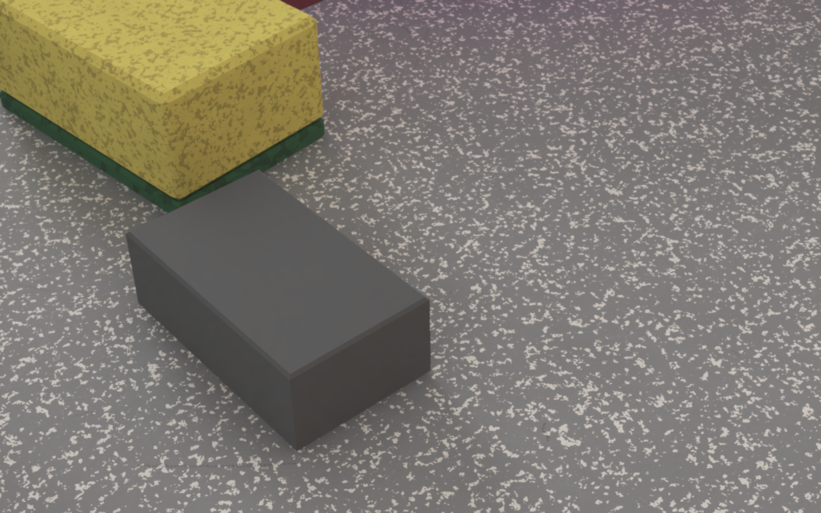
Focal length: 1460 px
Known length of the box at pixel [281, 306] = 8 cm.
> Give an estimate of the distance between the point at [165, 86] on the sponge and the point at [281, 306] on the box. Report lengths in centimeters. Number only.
8.7
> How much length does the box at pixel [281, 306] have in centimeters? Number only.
8
